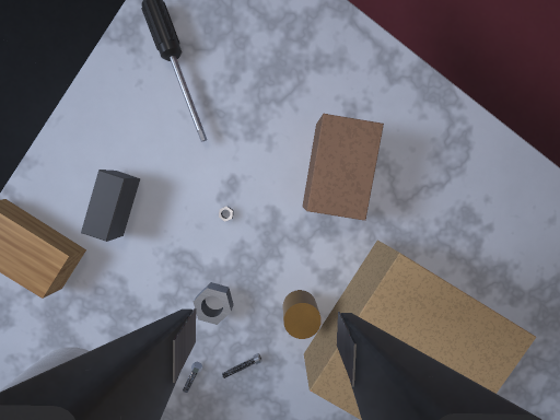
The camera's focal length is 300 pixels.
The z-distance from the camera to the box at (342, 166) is 245 millimeters.
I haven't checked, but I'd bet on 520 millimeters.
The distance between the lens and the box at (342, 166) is 245 millimeters.
